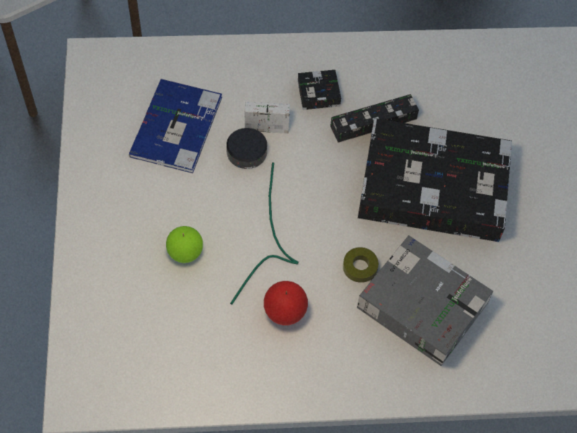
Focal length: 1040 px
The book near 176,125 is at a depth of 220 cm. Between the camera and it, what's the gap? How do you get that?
Distance from the camera: about 220.0 cm (from the question)
There's nothing to calculate: the depth is 220.0 cm.
